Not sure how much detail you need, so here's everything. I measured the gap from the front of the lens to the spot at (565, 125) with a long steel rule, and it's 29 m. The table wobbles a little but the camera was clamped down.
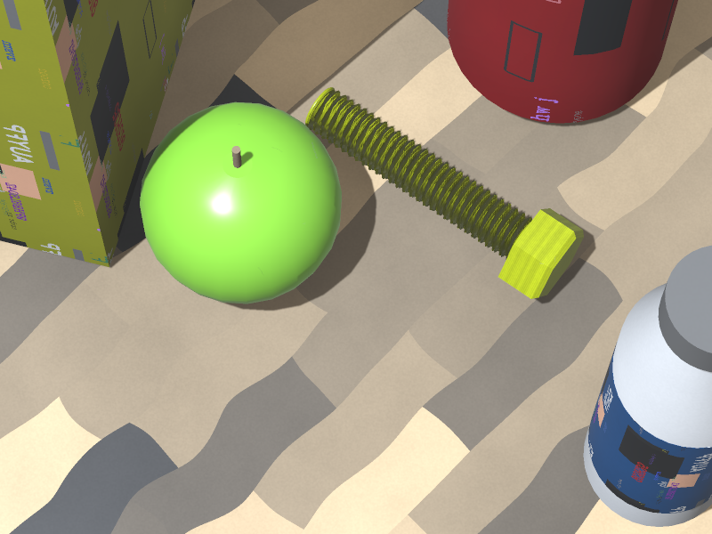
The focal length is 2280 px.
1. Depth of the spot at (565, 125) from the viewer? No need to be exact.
29 m can't be right. It looks like about 29 in.
